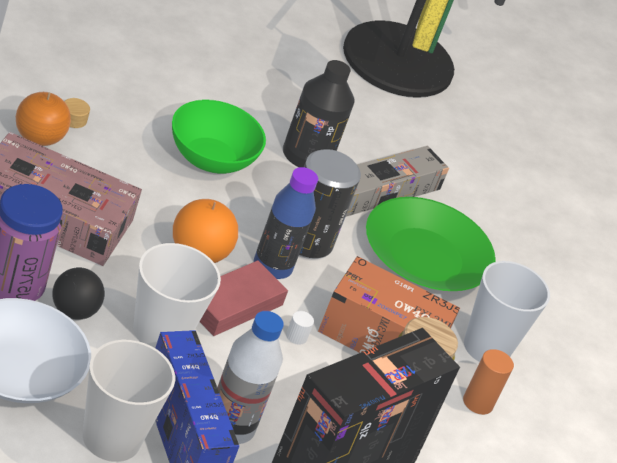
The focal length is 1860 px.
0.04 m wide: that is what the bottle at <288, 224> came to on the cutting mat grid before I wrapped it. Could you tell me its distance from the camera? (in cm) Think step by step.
Real span = 4.0 cm (from the question)
Edge pixels: (269, 215), (308, 229)
Span in pixels = sqrt((308 - 269)^2 + (229 - 215)^2) = 41 px
Distance from the camera = focal length * real span / span in pixels = 1860 * 4.0 / 41 = 181.5 cm
